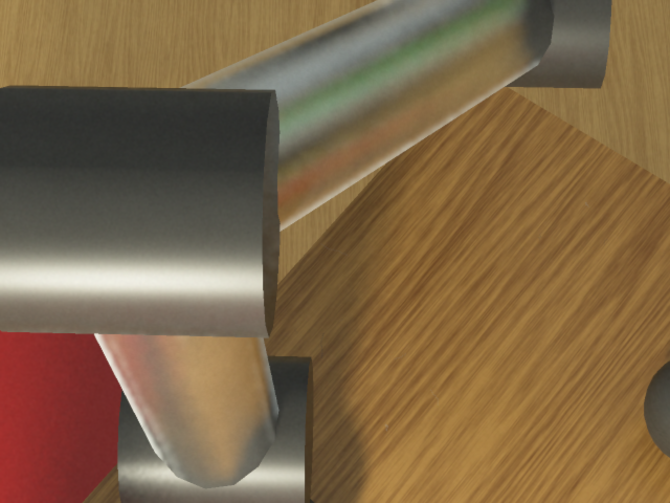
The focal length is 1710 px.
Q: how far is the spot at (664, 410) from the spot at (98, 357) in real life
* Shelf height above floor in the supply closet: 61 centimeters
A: 28.5 centimeters
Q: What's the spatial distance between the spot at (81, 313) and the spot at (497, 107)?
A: 54.7 centimeters
